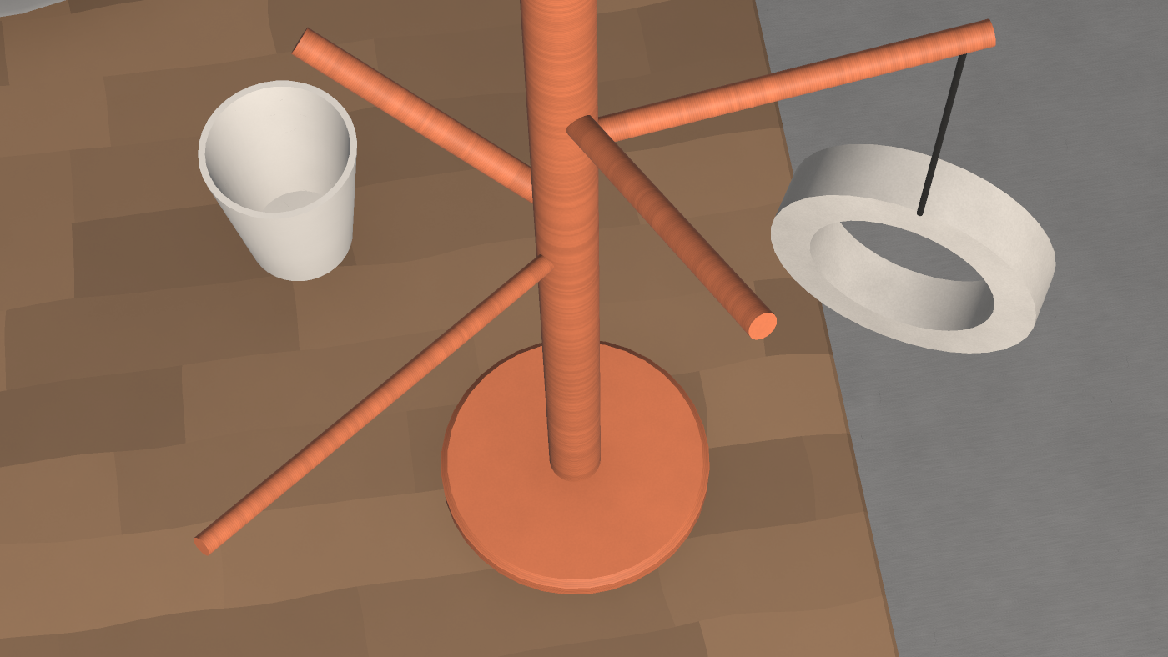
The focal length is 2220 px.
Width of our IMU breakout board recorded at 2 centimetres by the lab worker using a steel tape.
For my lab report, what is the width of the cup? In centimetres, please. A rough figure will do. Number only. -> 7
